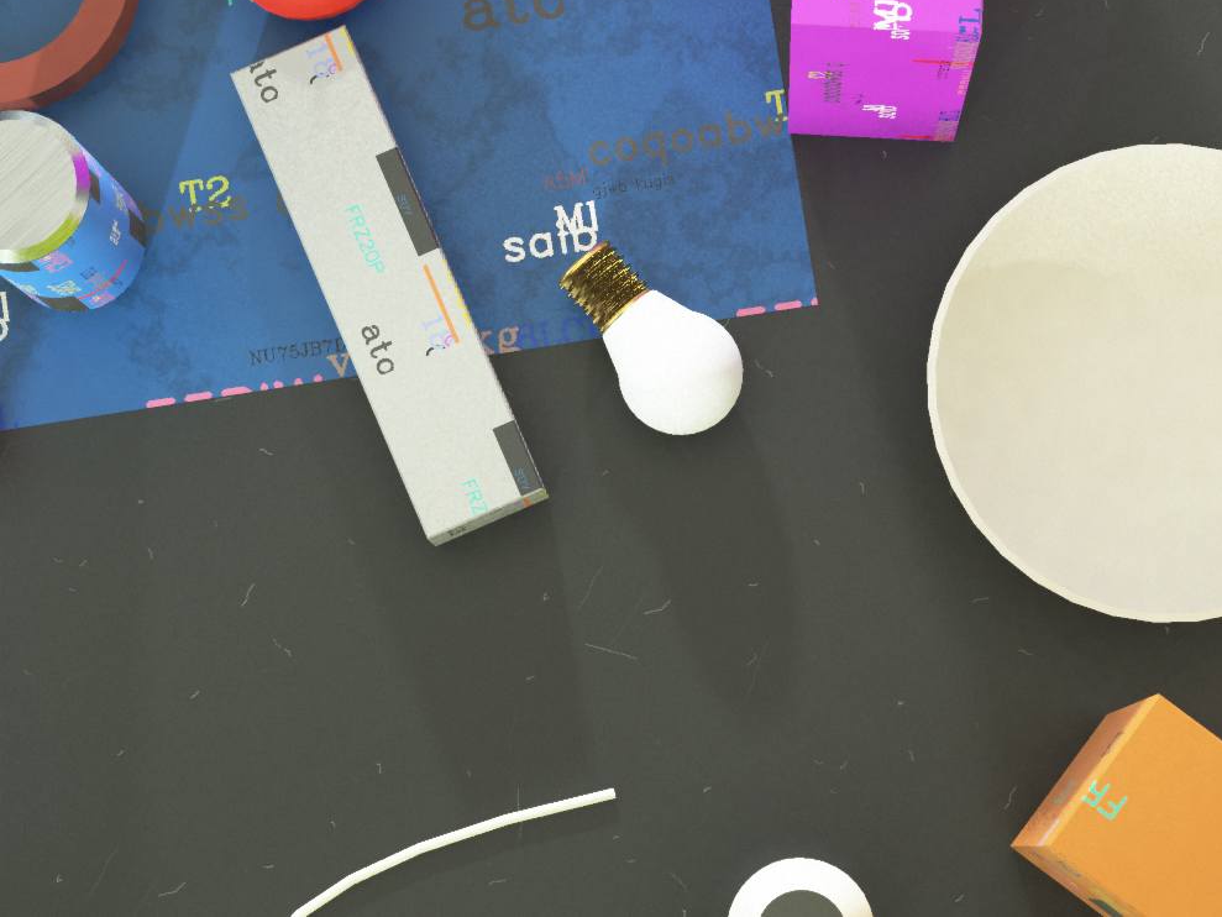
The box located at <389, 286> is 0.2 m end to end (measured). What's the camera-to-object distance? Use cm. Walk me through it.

True size ≈ 20.0 cm (given)
Endpoints: (287, 50), (489, 521)
Size in the image = √((489 − 287)² + (521 − 50)²) = 512 px
Focal length ≈ 4070 px
Depth = focal length × true size ÷ size in the image = 4070 × 20.0 ÷ 512 = 159.0 cm
